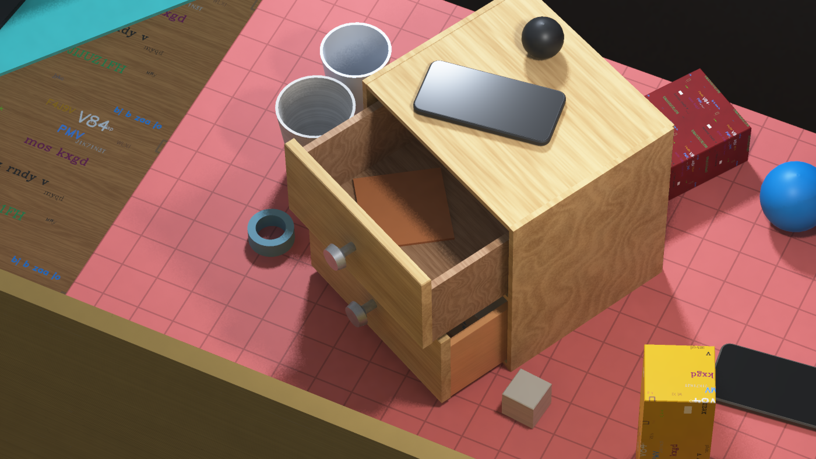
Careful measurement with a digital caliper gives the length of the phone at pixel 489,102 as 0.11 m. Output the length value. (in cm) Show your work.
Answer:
True size ≈ 11.0 cm (from the question)
No estimate is needed, so the answer is 11.0 cm.
